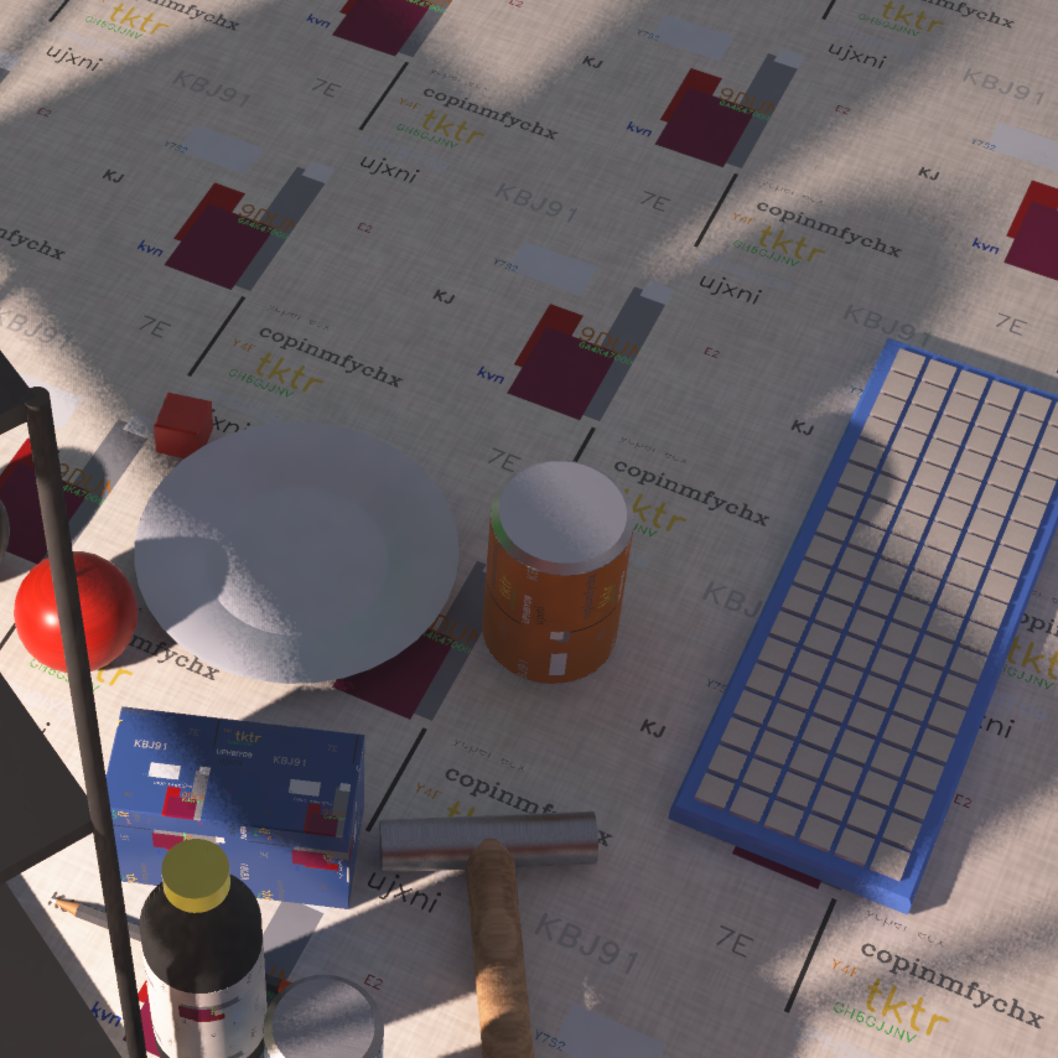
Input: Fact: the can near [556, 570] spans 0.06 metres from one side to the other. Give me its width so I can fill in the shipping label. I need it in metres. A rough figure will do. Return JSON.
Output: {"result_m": 0.06}
